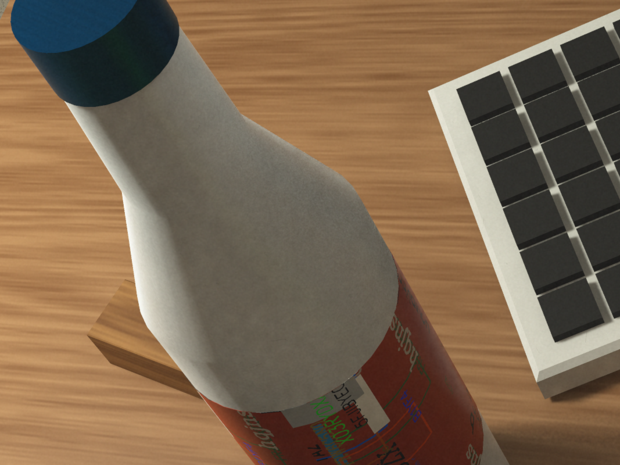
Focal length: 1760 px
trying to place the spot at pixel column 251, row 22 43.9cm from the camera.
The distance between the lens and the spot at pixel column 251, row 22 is 68.3cm.
